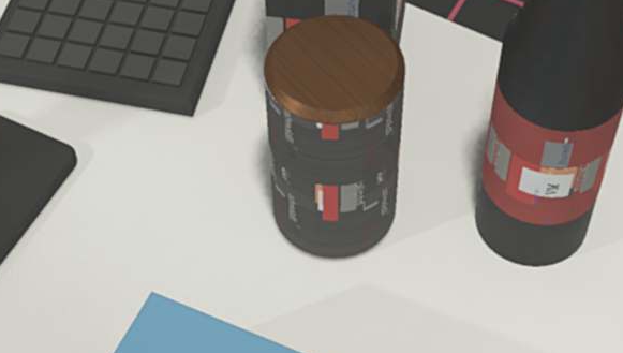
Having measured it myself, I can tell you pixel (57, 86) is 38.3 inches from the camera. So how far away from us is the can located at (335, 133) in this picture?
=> 30.3 inches.
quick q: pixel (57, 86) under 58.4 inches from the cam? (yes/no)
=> Yes.
